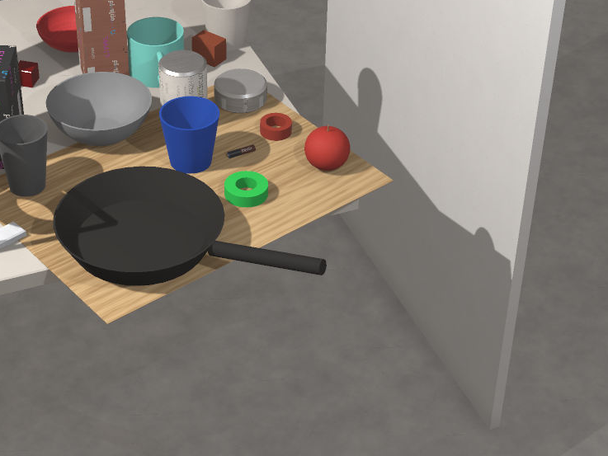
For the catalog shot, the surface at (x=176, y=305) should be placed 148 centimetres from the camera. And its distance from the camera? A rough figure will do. Around 289 centimetres
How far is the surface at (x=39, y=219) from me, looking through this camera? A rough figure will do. Around 213 centimetres
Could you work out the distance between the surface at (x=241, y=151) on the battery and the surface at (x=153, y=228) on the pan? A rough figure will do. Around 22 centimetres
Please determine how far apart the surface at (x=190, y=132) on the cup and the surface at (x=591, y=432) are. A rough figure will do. Around 99 centimetres
